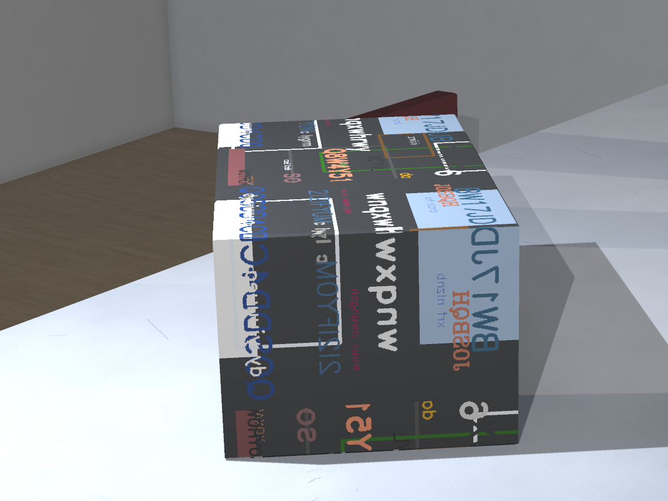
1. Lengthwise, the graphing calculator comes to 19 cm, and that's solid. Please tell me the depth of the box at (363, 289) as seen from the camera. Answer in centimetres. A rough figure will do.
49 cm
